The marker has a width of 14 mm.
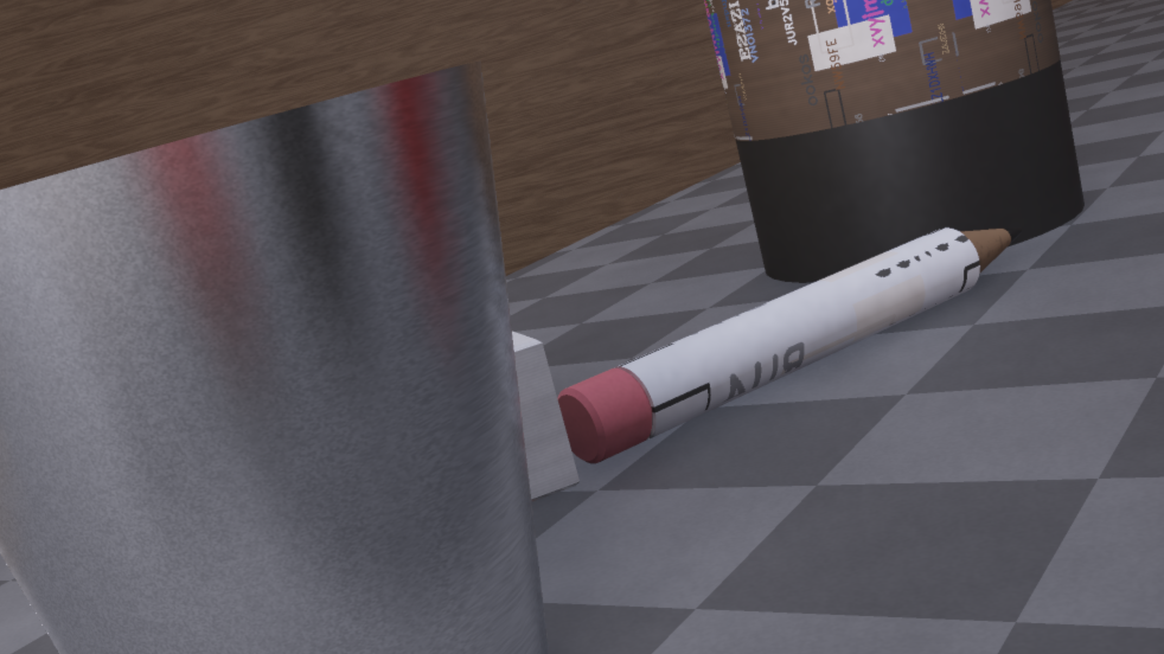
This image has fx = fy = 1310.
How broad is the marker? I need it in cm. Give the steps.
Physical size: about 1.4 cm (your figure)
No estimate is needed, so the answer is 1.4 cm.
